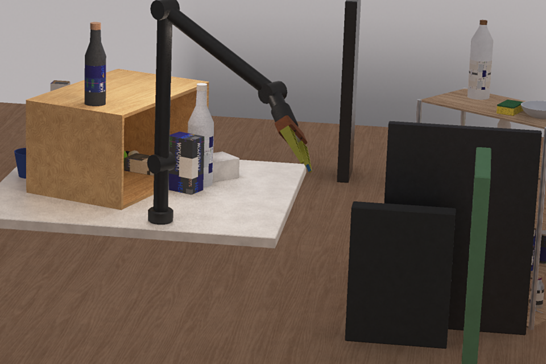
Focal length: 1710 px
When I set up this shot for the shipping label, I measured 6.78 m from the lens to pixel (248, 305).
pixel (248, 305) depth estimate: 6.78 m
